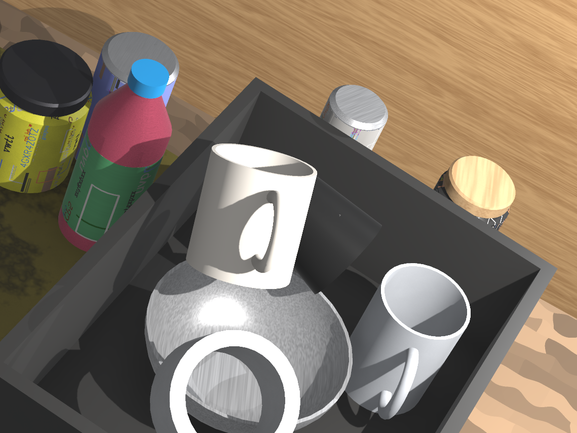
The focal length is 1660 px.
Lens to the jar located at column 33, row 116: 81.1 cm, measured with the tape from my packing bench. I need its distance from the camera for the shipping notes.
81.1 cm.
